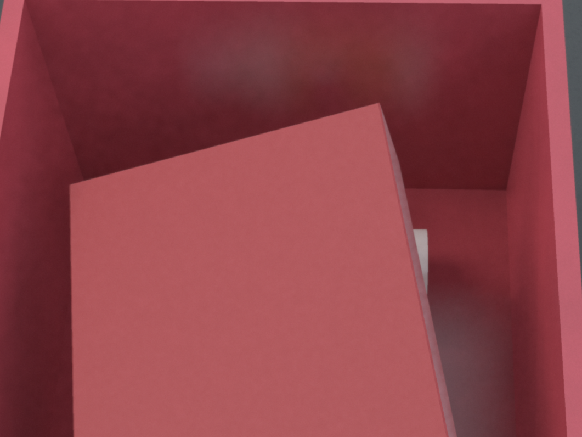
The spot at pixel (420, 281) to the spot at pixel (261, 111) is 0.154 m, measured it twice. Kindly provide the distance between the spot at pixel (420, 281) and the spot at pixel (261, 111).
0.154 m
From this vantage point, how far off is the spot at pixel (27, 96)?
0.569 m
